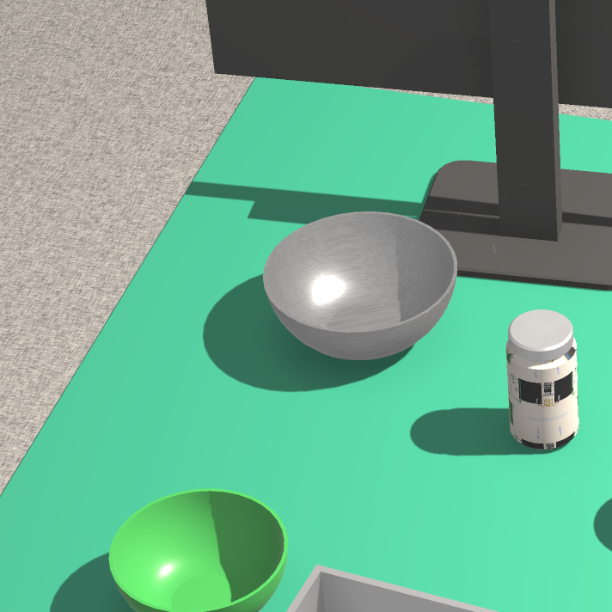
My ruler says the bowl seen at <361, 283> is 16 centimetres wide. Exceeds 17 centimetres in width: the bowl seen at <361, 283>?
No
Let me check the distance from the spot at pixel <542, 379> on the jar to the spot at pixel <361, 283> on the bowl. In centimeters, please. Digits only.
27
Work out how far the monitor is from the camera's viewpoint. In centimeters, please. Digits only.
244
